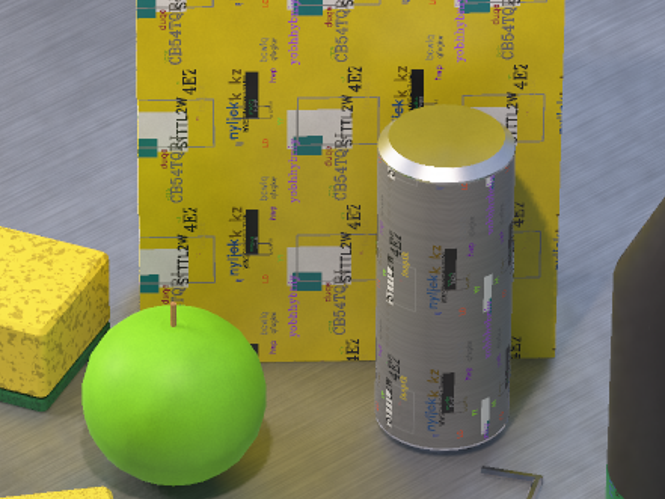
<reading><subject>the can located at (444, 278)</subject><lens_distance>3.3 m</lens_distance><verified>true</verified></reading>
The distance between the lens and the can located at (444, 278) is 3.3 m.
